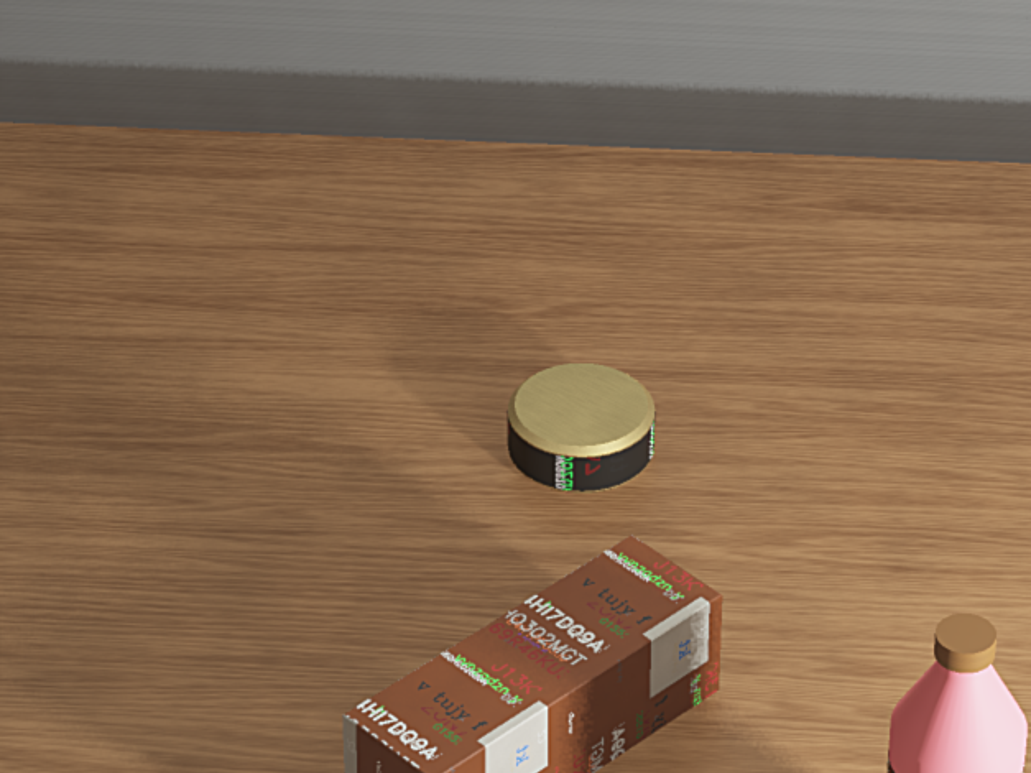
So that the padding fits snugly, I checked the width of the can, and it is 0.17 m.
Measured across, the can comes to 0.17 m.
